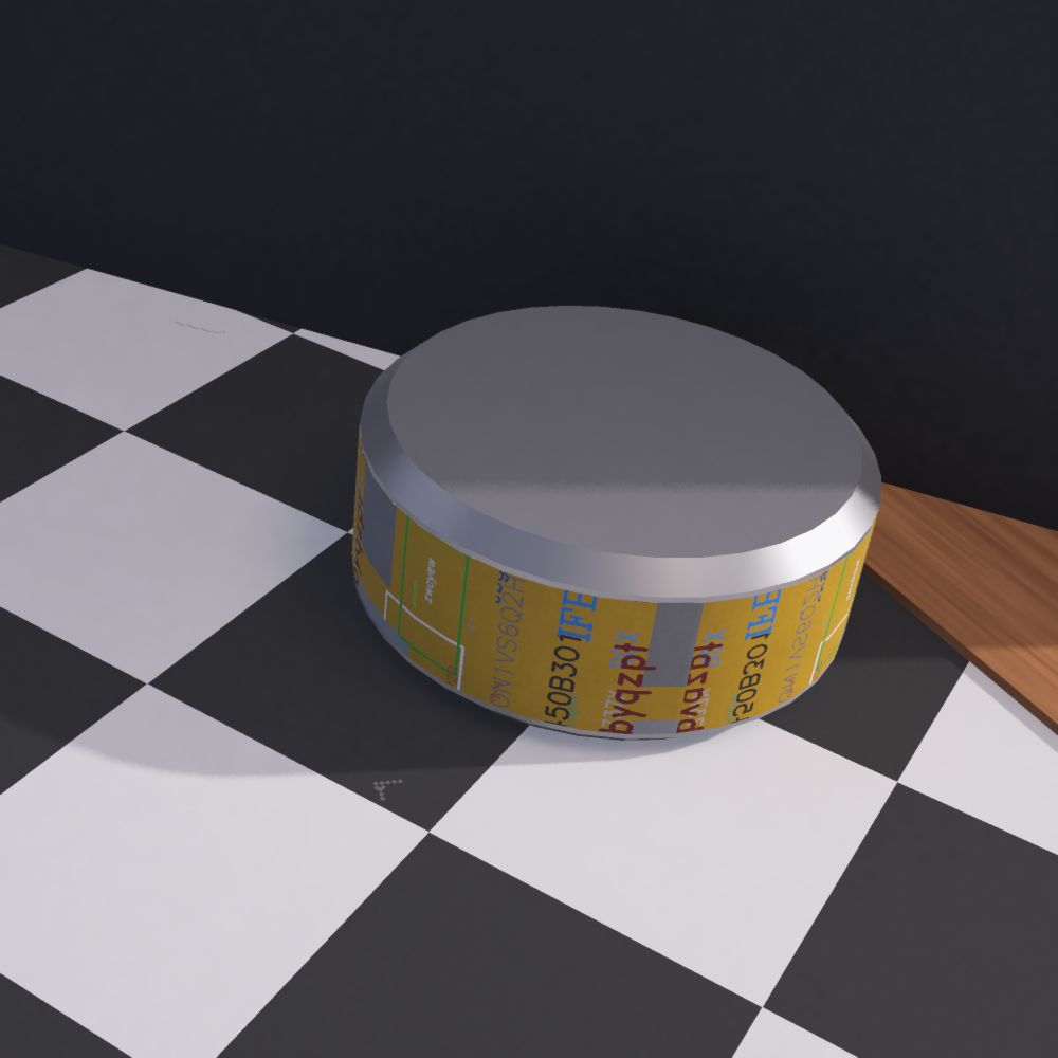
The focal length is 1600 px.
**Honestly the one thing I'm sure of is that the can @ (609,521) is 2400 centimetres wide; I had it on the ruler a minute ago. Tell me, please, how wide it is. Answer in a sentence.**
That 2400 centimetres doesn't fit this picture. I'd estimate 8 centimetres.

